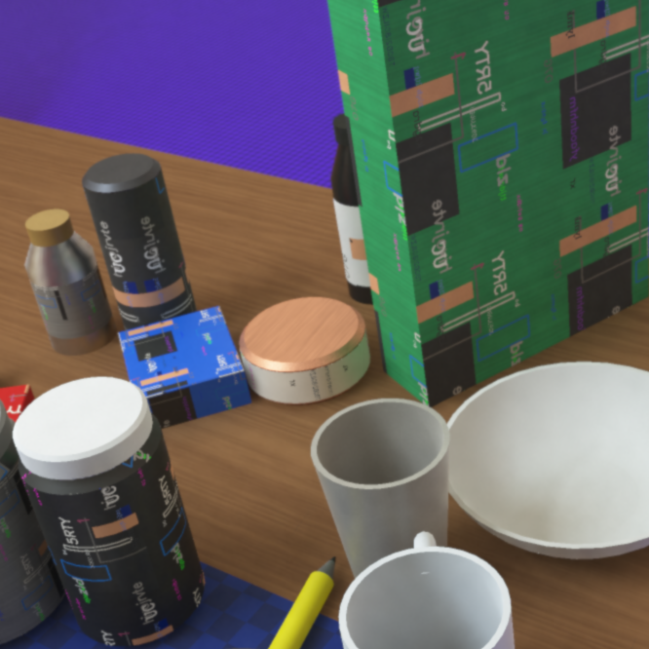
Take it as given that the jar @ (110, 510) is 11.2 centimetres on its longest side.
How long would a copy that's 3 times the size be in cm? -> 33.6 cm.
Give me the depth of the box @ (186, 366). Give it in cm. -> About 62.3 cm.
